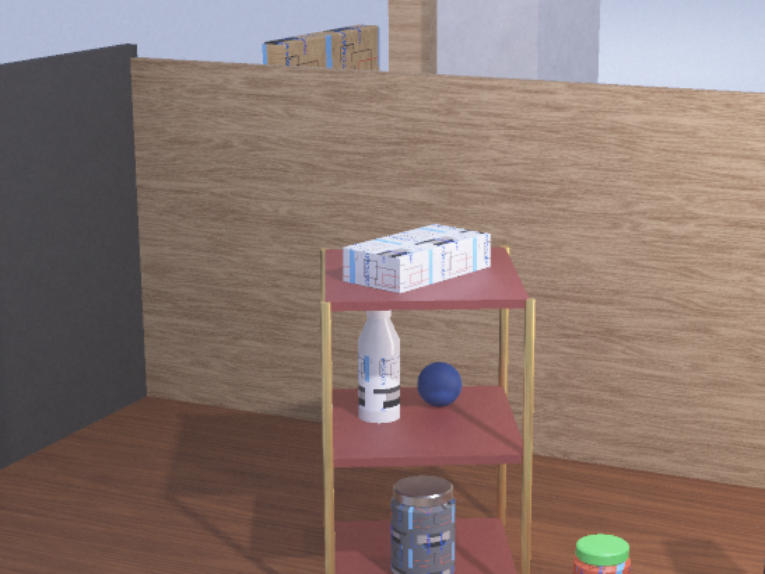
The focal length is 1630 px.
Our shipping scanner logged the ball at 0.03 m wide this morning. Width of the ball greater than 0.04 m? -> nope
